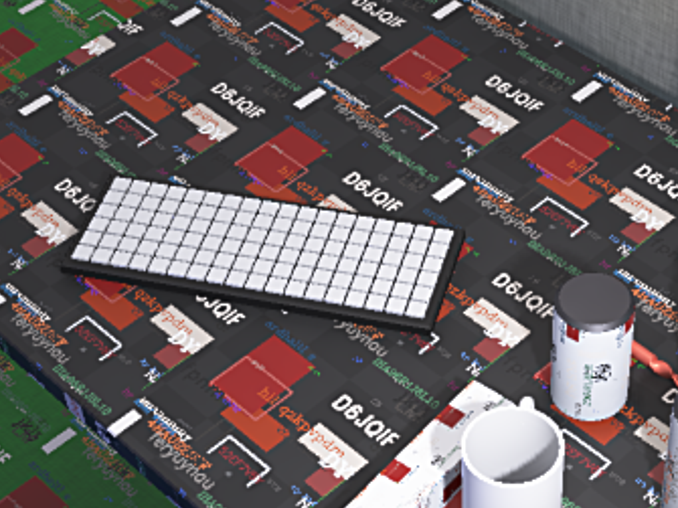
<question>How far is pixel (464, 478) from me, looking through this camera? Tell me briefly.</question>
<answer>It's roughly 126cm from the lens.</answer>
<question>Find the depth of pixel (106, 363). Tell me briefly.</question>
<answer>Looks like 148cm.</answer>
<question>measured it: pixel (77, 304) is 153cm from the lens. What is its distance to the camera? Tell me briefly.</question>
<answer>153cm.</answer>
